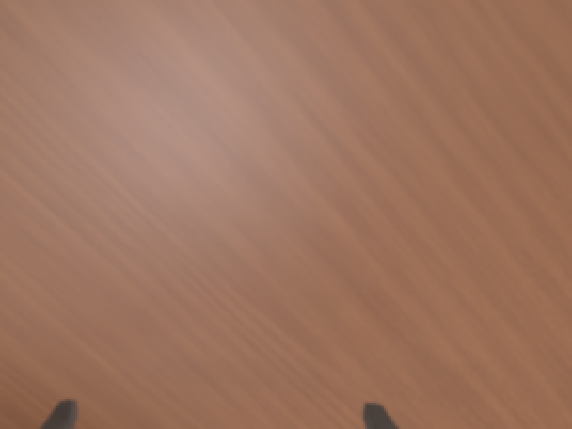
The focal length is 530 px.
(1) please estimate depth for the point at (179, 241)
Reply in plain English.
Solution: Maybe 0.129 metres.
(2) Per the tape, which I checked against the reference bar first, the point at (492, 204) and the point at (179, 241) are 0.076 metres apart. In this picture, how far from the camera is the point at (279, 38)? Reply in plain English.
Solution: 0.116 metres from the camera.
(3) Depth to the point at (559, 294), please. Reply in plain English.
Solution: Depth: 0.146 metres.
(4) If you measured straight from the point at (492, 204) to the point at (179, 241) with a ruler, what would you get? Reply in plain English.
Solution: Using the given value, 0.076 metres.
